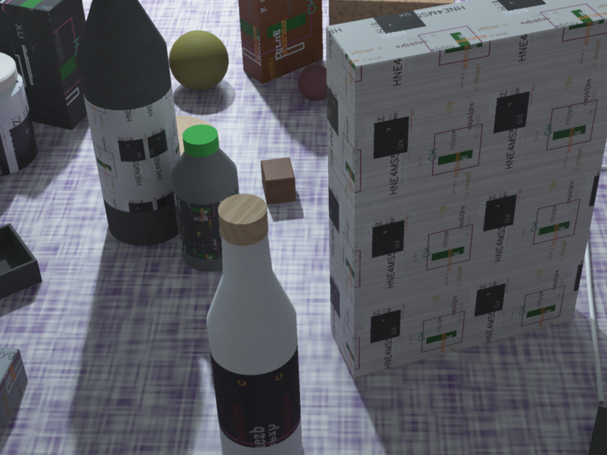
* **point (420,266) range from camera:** 0.781 m
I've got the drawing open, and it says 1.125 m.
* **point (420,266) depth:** 1.125 m
